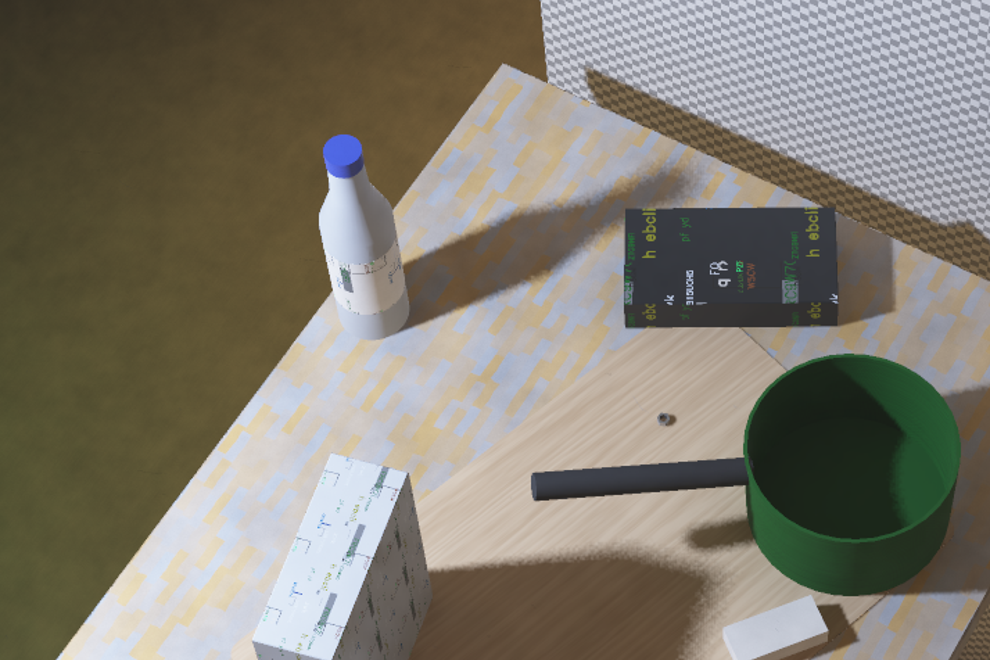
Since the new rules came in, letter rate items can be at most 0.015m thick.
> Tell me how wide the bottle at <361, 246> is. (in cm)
6
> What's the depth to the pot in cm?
233
